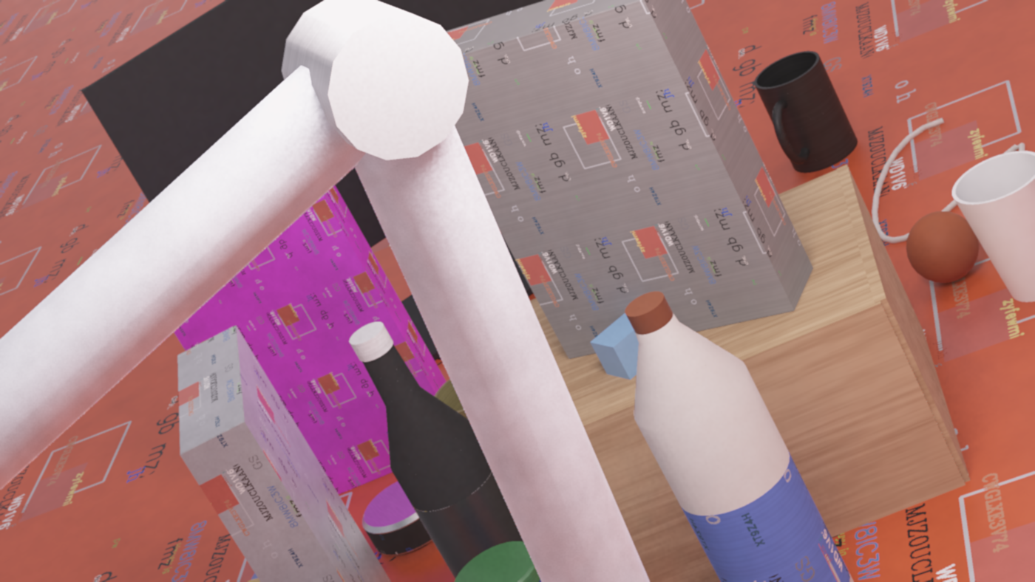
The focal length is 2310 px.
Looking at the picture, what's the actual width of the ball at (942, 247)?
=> 0.2 feet
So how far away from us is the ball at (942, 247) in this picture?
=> 6.8 feet
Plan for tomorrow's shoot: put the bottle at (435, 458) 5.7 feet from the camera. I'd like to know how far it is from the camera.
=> 6 feet
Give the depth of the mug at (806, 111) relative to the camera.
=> 7.9 feet
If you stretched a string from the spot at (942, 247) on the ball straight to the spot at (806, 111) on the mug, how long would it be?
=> 1.2 feet
